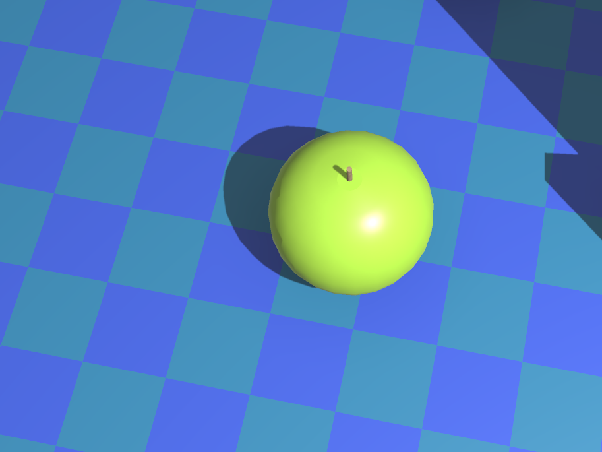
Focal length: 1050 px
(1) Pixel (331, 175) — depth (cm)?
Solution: About 47.5 centimetres.
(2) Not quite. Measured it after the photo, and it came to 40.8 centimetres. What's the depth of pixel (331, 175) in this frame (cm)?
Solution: 40.8 centimetres.
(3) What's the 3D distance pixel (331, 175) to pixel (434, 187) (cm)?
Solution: About 8 centimetres.
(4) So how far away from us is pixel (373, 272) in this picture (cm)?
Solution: About 41.2 centimetres.
